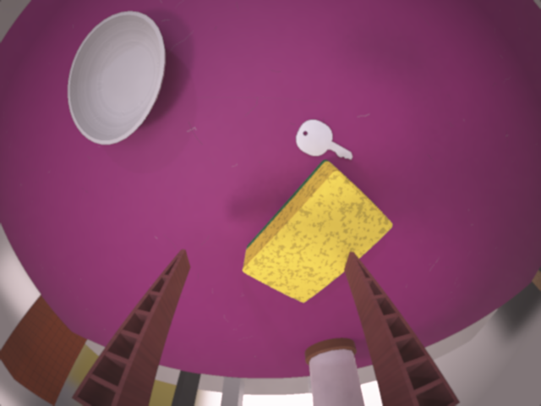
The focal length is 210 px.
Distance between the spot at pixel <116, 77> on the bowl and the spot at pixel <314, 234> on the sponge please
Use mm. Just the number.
216

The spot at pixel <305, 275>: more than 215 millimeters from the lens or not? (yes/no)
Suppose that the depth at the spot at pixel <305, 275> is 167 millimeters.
No

